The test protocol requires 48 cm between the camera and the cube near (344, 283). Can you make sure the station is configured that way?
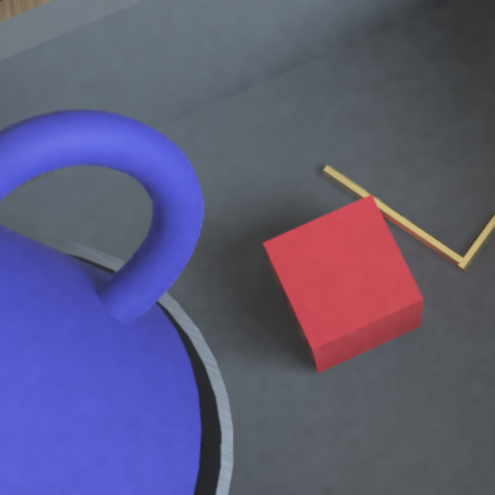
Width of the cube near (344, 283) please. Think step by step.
Distance from the camera ≈ 34.3 cm
Opposite edges: (289, 308), (401, 256)
Apparent size = sqrt((401 - 289)^2 + (308 - 256)^2) = 123 px
Focal length ≈ 1380 px
True size = distance from the camera * apparent size / focal length = 34.3 * 123 / 1380 = 3.1 cm
